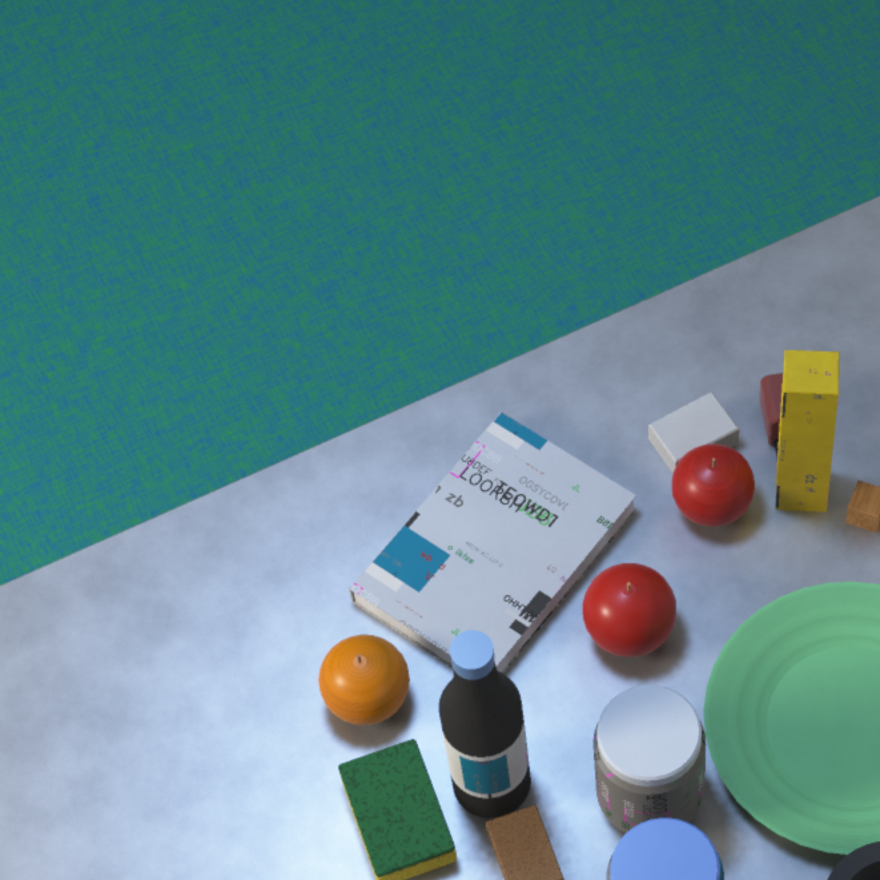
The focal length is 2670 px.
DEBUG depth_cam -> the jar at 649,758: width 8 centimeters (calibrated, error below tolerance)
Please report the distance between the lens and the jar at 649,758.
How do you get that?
Physical size = 8.0 cm (your figure)
Edges: (594, 758), (704, 758)
Apparent size = 704 - 594 = 110 px
Depth = focal length × physical size / apparent size = 2670 × 8.0 / 110 = 194.2 cm
